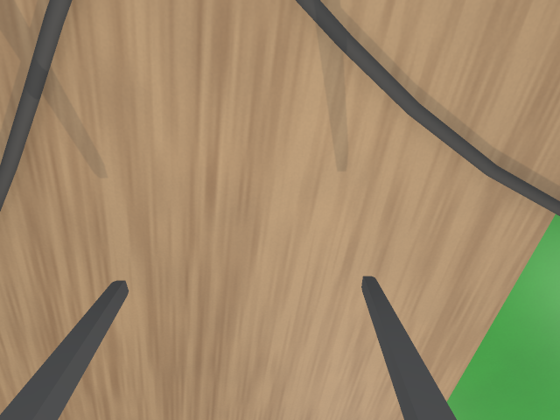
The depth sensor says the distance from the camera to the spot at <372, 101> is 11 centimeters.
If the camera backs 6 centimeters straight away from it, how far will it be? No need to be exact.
It works out to 17 centimeters.
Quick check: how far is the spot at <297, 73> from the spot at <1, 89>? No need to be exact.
I get 10 centimeters.
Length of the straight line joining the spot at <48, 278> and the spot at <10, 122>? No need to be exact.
7 centimeters
